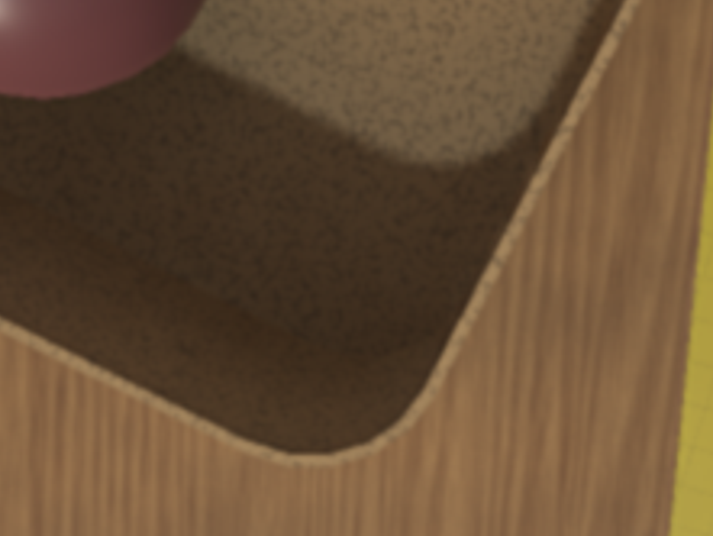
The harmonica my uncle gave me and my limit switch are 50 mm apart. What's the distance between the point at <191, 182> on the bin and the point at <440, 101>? Roughly 55 mm.
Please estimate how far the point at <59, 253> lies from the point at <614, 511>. Roughly 129 mm.
